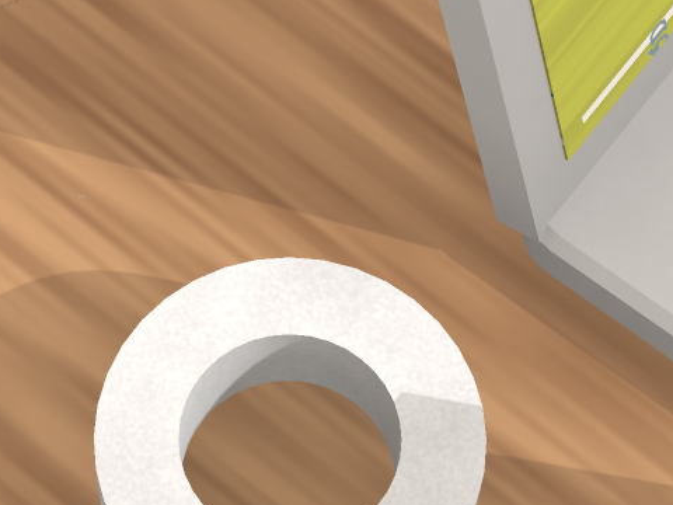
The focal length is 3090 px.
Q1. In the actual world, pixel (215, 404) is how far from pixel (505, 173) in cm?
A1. Approx. 5.6 cm.

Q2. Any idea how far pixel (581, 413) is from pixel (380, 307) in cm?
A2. Approx. 3.7 cm.

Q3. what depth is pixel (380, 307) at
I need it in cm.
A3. Approx. 45.1 cm.

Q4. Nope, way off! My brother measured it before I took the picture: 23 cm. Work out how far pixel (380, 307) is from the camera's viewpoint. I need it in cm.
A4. 23 cm.

